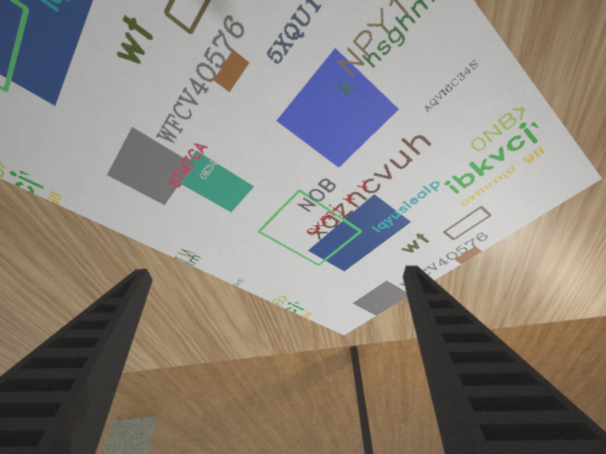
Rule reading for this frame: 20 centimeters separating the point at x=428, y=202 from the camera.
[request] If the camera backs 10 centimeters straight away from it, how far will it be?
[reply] Going by the figure you gave, it's 30 centimeters.
